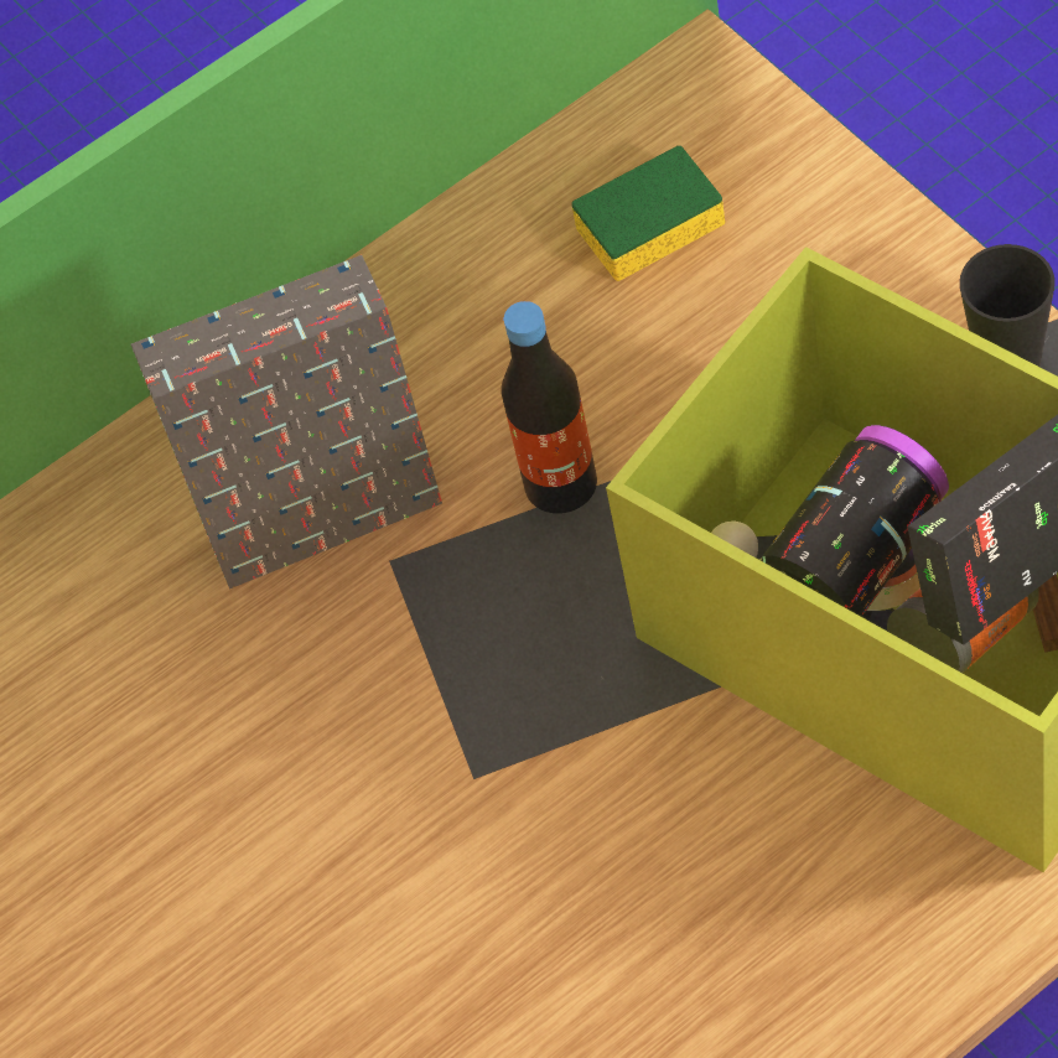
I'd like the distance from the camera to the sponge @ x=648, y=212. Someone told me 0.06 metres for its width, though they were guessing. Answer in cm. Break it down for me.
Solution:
True size ~ 7.9 cm
Endpoints: (627, 172), (670, 252)
Size in the image = sqrt((670 - 627)**2 + (252 - 172)**2) = 91 px
Focal length ~ 3310 px
Depth = focal length * true size / size in the image = 3310 * 7.9 / 91 = 287.4 cm
